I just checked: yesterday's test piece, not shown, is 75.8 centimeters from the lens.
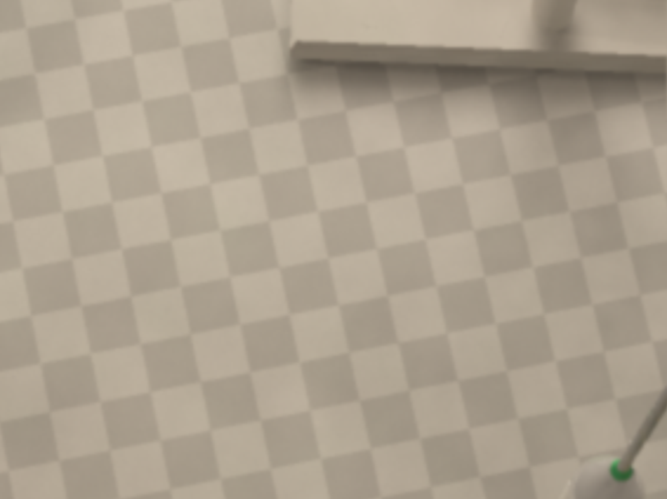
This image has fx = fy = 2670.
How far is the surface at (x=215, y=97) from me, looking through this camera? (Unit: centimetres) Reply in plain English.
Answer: The surface at (x=215, y=97) sits about 82.9 centimetres away.
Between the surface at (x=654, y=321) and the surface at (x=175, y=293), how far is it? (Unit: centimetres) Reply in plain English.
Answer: It's about 14.6 centimetres.
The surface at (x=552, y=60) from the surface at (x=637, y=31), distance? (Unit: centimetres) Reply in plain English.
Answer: approx 2.8 centimetres
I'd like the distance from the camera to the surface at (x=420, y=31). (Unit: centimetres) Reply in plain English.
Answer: That's 82.4 centimetres.
